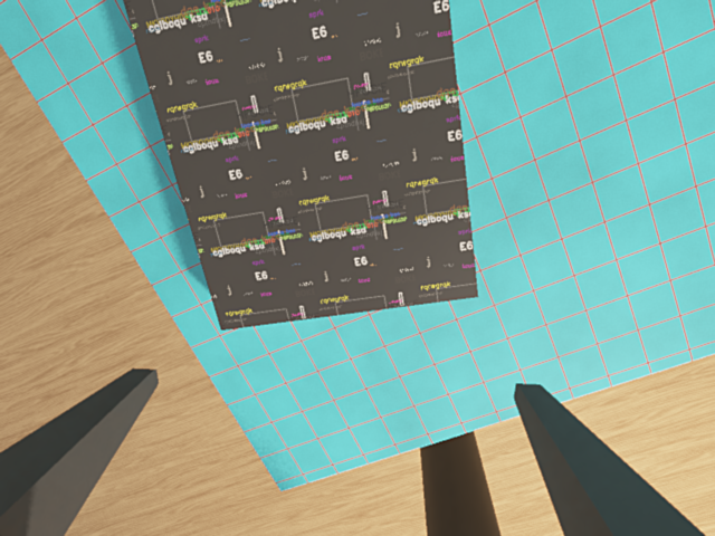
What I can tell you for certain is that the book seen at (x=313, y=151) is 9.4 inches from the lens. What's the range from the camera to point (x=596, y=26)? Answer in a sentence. The depth is 9.1 inches.
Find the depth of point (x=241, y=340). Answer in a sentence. The depth is 12.1 inches.
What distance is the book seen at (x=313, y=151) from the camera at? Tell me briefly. Based on your figure, 9.4 inches.
